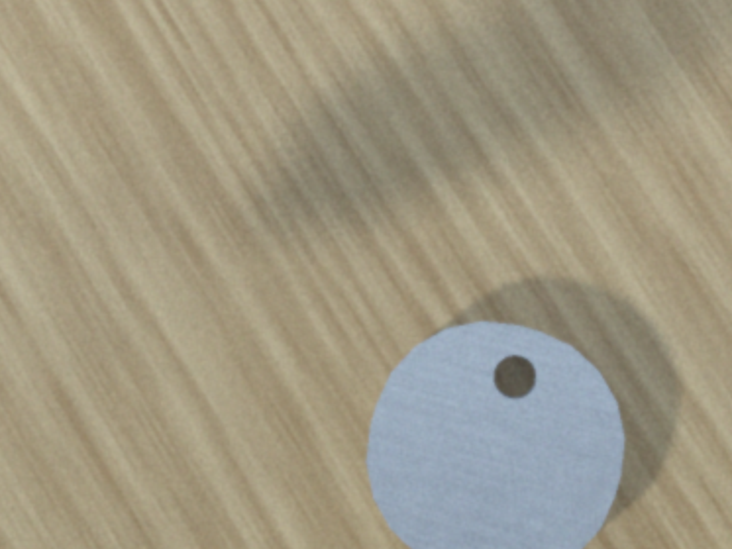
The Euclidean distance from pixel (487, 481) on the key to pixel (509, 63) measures 1.6 inches.
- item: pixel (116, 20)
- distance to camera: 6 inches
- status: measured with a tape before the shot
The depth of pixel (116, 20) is 6 inches.
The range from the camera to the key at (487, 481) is 5.7 inches.
